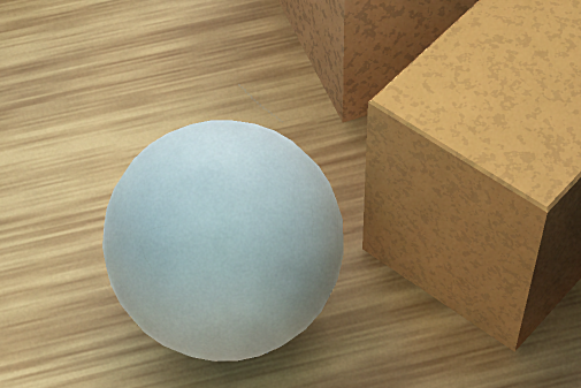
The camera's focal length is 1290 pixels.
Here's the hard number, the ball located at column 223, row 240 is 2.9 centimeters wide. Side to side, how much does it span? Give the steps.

Actual size = 2.9 cm (as stated)
Answer: 2.9 cm
